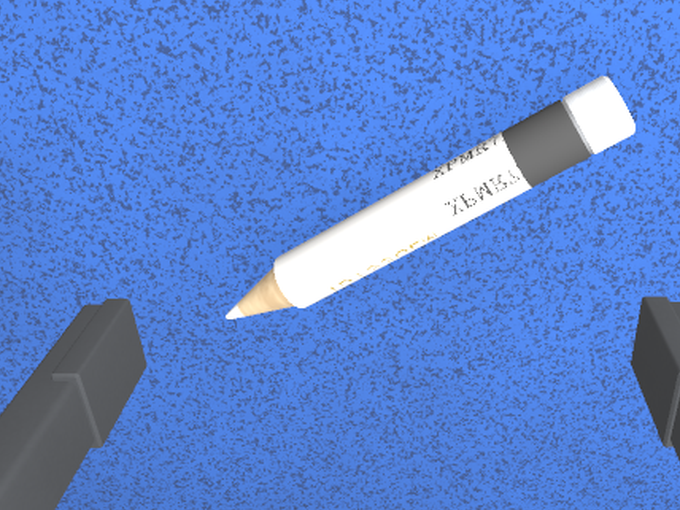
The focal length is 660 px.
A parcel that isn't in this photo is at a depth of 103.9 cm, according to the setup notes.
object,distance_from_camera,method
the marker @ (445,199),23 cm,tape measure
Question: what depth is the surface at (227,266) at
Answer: The distance between the lens and the surface at (227,266) is 28.2 cm.

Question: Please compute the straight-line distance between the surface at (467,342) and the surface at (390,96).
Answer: Measured point to point, the surface at (467,342) and the surface at (390,96) are 12.1 cm apart.

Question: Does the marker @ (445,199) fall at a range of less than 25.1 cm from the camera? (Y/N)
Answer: Y

